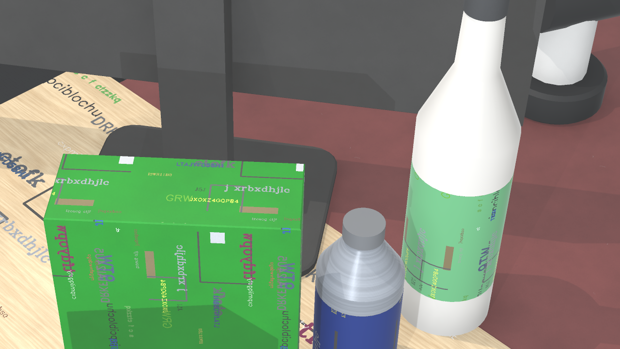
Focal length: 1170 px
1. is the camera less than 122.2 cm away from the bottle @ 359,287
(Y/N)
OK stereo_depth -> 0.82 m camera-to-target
Y
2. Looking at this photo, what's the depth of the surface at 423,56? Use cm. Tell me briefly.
The scene depth at the surface at 423,56 is 91.2 cm.
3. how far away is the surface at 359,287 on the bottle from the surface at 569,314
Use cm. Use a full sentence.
The surface at 359,287 on the bottle and the surface at 569,314 are 23.1 cm apart.
